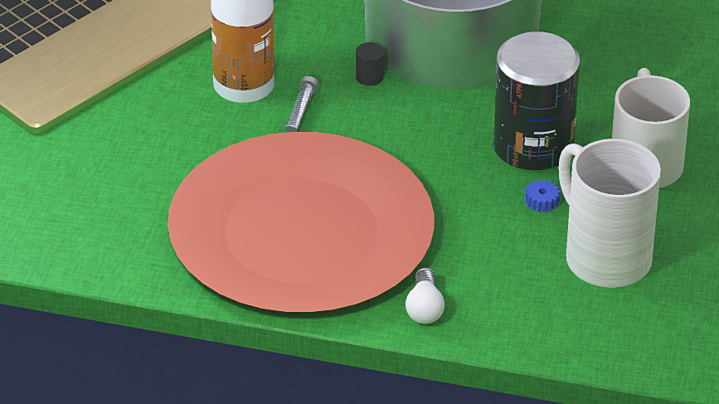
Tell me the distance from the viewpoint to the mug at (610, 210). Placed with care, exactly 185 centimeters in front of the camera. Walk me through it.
Distance from the camera ≈ 185.0 cm (as stated)
No estimate is needed, so the answer is 185.0 cm.
